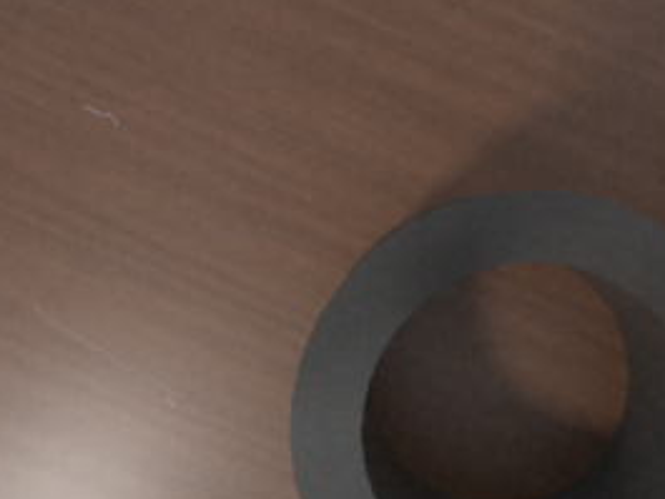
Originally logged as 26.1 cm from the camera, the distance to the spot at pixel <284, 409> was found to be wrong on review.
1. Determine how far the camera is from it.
20.3 cm
